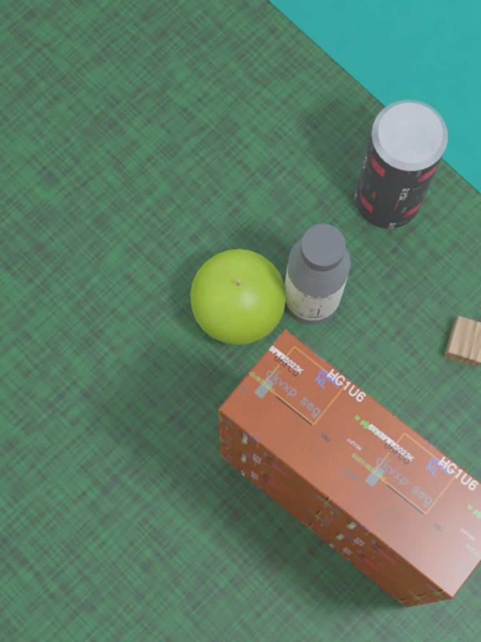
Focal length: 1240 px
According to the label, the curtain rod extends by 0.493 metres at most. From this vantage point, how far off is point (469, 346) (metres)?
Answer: 0.943
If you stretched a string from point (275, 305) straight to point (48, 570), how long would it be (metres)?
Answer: 0.257
